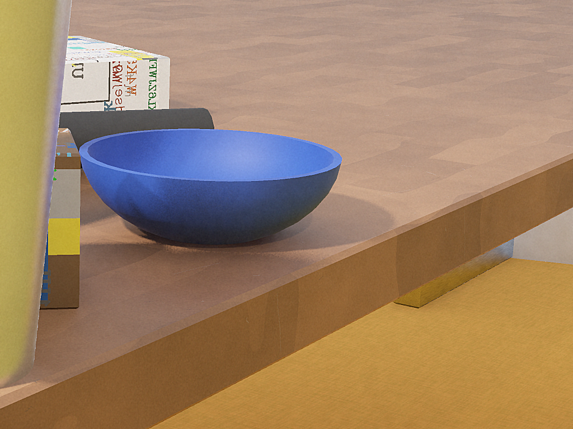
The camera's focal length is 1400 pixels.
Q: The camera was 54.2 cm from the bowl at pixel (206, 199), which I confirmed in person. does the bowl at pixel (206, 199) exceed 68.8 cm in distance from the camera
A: No
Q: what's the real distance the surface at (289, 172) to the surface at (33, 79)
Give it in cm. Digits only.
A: 25.2
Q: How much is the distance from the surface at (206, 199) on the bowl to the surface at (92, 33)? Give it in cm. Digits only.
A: 76.4
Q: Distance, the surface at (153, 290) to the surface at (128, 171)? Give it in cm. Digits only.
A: 6
